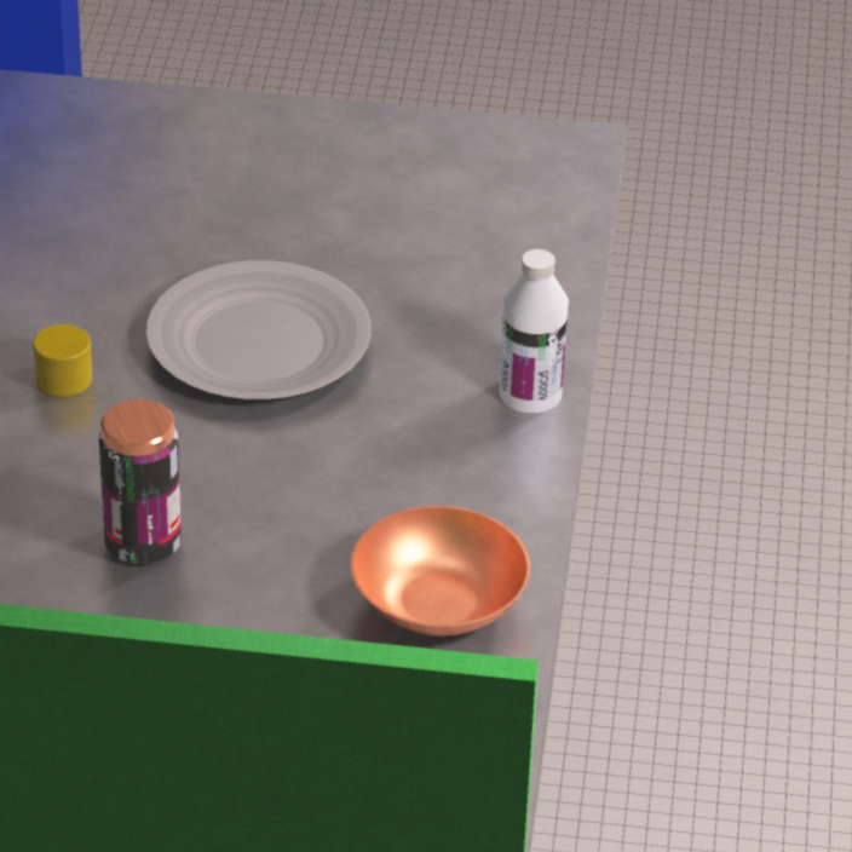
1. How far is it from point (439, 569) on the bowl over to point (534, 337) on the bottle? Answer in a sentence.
The 3D distance between point (439, 569) on the bowl and point (534, 337) on the bottle comes to 0.26 m.
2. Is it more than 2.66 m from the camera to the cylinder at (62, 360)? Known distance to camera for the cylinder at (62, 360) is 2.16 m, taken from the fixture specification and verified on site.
No
